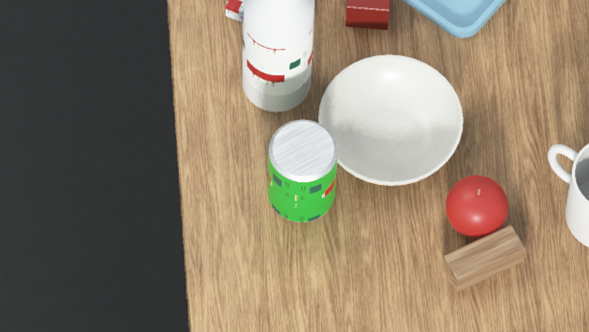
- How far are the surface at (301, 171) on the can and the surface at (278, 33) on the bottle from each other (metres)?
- 0.15 m
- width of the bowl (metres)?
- My estimate is 0.14 m.
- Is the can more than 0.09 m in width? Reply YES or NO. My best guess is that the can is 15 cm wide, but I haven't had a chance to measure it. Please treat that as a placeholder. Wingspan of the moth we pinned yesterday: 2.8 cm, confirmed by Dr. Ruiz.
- NO.
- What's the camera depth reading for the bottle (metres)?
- Its depth is about 4.42 m.
